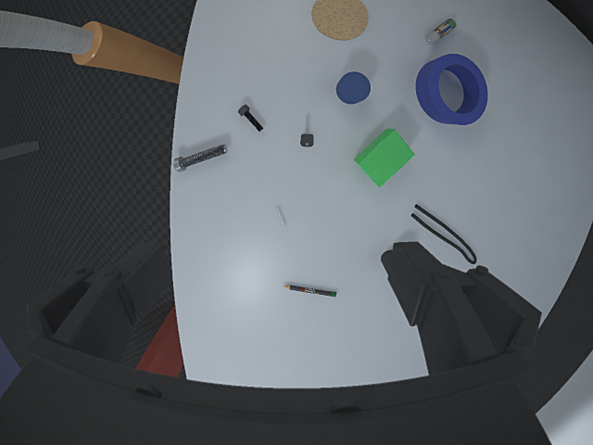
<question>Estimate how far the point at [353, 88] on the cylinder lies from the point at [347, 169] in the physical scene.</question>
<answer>My estimate is 12.7 centimeters.</answer>
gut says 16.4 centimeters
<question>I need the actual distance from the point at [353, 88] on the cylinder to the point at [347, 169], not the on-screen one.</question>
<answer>About 12.7 centimeters, straight-line.</answer>
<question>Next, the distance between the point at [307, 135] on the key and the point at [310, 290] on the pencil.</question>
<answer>Looks like 27.3 centimeters.</answer>
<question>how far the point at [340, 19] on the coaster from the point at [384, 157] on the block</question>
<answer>Roughly 22.5 centimeters.</answer>
